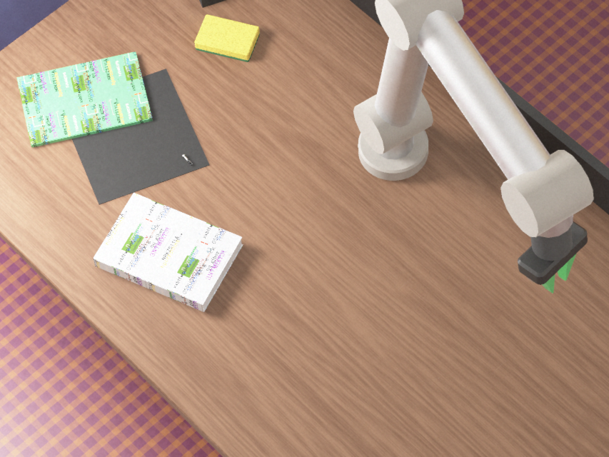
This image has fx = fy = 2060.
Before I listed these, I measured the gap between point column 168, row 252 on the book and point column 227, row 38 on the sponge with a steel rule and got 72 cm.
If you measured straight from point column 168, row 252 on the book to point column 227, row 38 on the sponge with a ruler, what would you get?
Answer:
72 cm.
